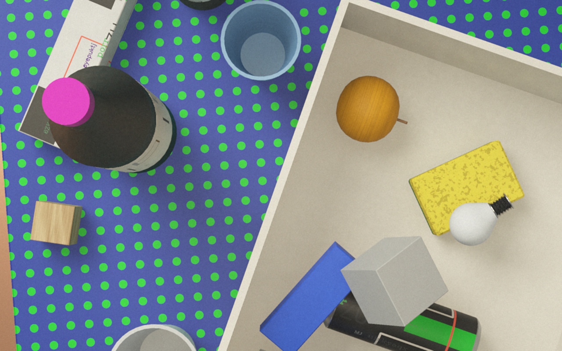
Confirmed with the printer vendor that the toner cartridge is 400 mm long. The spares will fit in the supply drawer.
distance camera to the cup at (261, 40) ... 922 mm
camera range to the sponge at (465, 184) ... 892 mm
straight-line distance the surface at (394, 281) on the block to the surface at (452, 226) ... 103 mm
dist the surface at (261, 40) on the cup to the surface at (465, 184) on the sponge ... 230 mm
